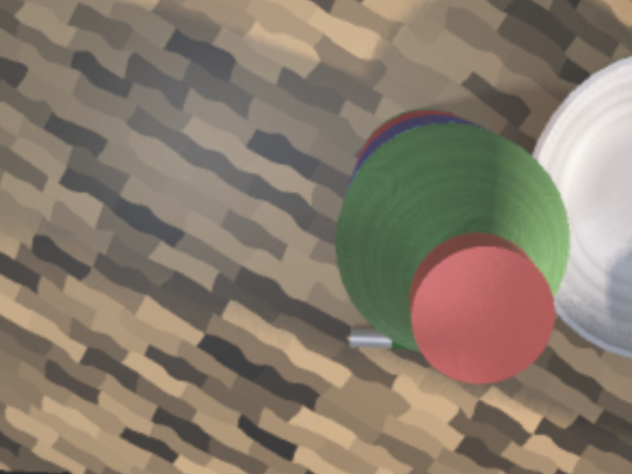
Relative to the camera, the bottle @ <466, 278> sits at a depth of 13.6 centimetres.
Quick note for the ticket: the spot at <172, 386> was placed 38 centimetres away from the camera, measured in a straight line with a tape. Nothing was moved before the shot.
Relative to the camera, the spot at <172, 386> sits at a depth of 38 centimetres.
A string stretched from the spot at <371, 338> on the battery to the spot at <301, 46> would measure 15.2 centimetres.
